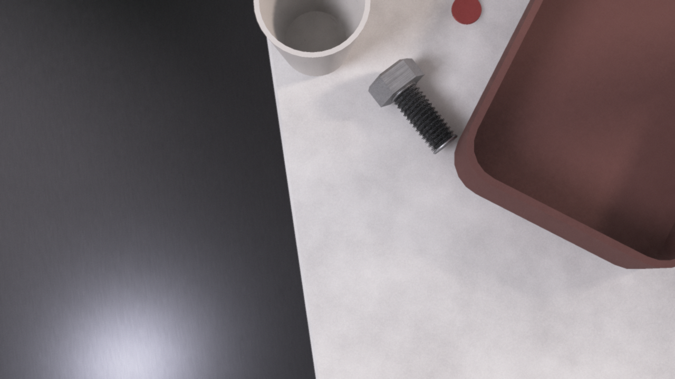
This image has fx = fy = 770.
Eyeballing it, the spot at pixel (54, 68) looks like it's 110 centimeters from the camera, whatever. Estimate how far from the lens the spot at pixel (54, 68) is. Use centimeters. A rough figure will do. Approximately 136 centimeters.
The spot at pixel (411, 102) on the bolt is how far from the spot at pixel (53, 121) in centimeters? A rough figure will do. They're about 102 centimeters apart.
